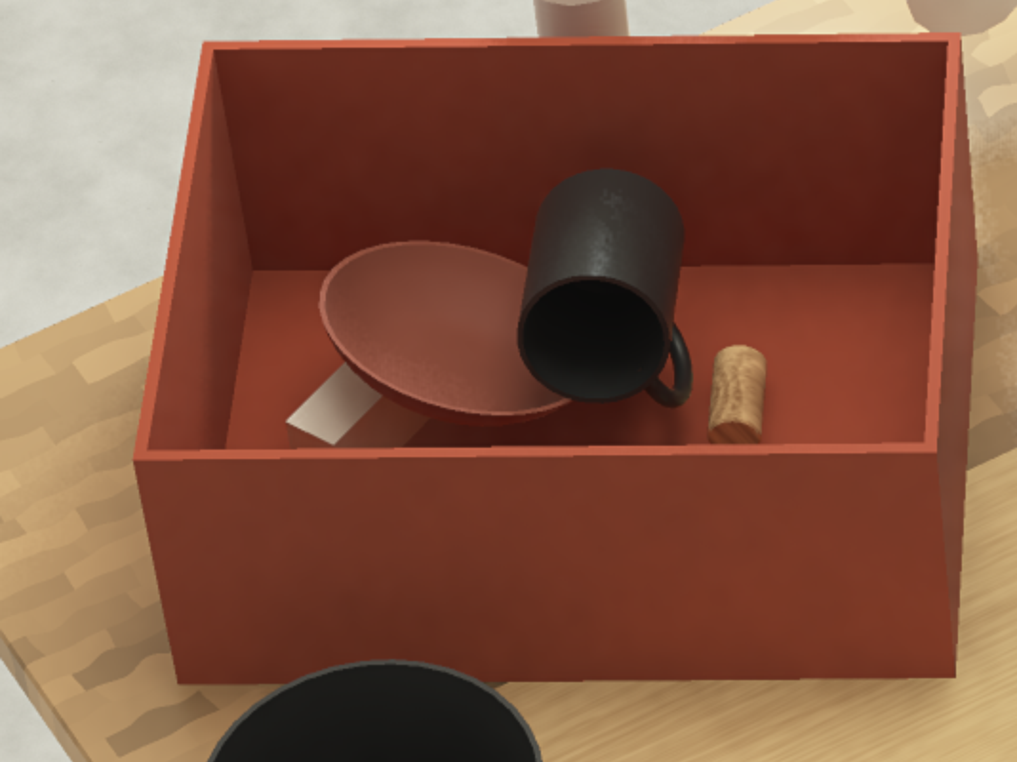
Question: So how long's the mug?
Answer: approx. 0.12 m

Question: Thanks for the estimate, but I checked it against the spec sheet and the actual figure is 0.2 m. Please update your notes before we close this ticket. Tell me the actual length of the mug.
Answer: 0.2 m

